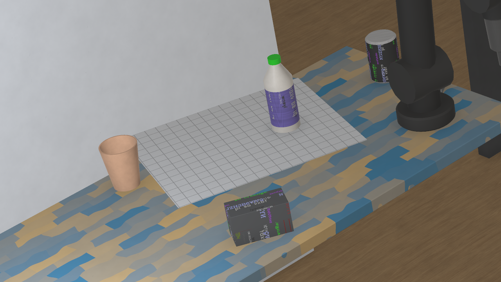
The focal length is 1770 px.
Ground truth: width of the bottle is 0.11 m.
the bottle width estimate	0.11 m
